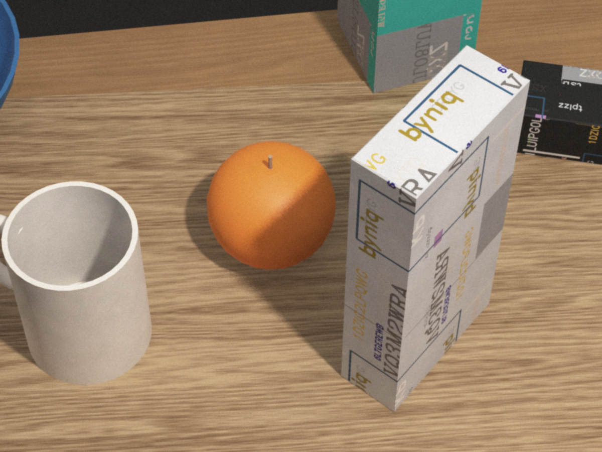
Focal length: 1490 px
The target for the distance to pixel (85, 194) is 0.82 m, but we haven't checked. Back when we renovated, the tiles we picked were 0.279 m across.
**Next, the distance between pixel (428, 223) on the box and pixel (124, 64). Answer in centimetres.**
35.8 cm

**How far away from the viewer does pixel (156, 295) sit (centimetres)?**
89.2 cm

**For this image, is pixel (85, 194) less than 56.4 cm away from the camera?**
nope

